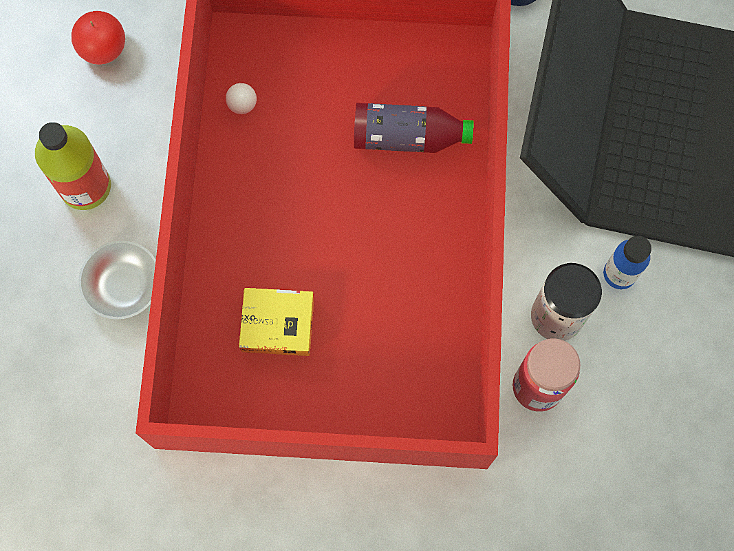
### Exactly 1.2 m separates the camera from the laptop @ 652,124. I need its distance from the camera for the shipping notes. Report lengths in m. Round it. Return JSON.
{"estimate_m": 1.2}

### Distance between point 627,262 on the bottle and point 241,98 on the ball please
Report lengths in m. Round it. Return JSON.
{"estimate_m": 0.4}

